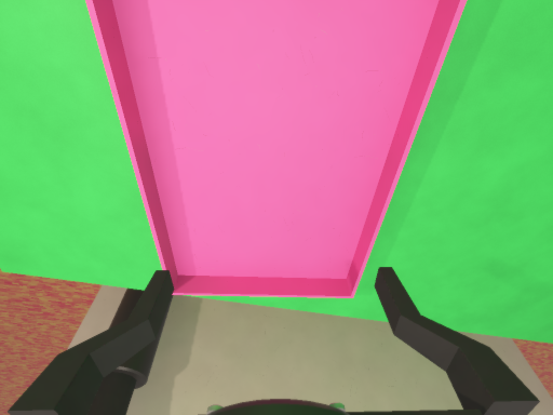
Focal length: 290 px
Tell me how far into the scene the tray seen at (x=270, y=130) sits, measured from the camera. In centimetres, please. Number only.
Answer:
22.4
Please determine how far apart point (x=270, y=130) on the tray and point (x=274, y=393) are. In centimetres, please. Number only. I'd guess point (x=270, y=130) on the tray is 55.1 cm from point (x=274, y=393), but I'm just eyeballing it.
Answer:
56.5
